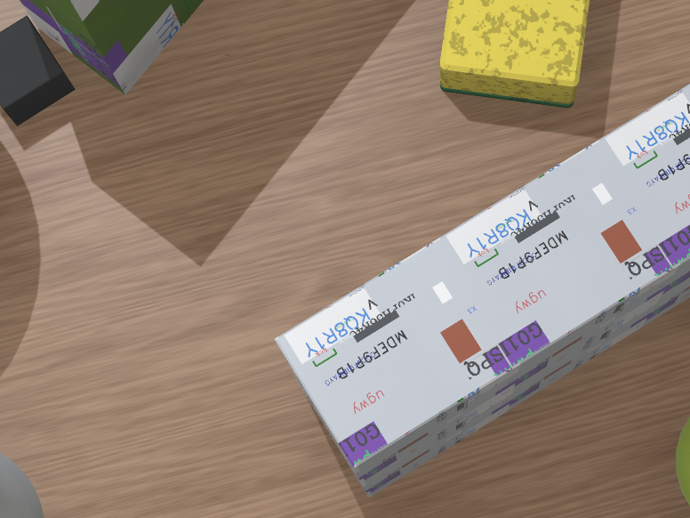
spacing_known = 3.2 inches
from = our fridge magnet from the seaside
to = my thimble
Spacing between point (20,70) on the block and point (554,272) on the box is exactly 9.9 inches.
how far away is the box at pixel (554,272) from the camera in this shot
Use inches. around 26.7 inches
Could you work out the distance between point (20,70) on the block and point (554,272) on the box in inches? 9.9 inches
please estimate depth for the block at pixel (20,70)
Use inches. around 32.1 inches
